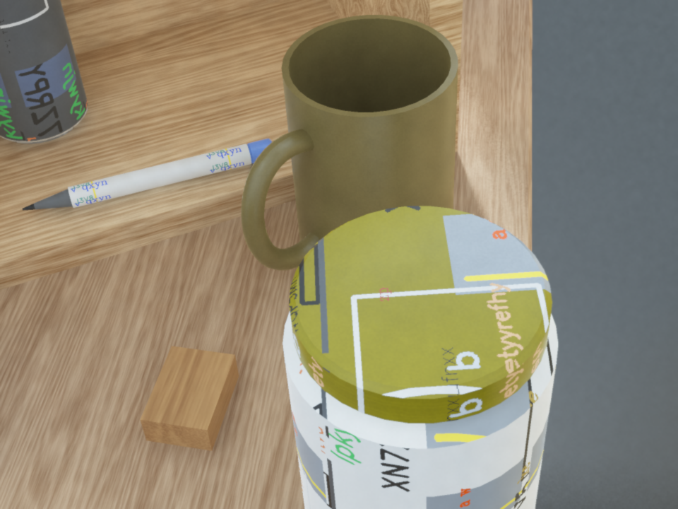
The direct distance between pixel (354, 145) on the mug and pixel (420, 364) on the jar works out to 164 millimeters.
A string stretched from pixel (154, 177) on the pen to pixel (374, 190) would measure 133 millimeters.
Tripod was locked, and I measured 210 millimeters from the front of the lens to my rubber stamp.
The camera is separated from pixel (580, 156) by 1619 millimeters.
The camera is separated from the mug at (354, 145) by 433 millimeters.
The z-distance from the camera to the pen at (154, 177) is 528 millimeters.
